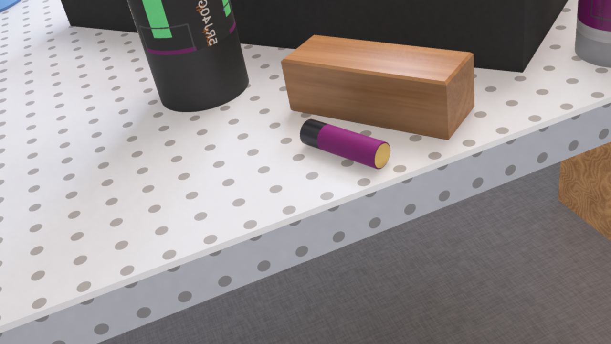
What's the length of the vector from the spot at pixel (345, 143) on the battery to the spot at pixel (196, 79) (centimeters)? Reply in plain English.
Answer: Looks like 11.8cm.
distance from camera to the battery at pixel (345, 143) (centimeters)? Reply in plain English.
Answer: 33cm, roughly.
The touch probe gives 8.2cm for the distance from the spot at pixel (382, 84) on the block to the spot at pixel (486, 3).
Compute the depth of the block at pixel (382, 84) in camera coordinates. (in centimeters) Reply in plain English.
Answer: 32.6cm.
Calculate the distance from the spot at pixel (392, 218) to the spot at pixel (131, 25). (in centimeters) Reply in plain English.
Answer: I get 30.4cm.
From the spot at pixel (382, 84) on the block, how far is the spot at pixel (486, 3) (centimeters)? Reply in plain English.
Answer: 8.2cm, as you mentioned.
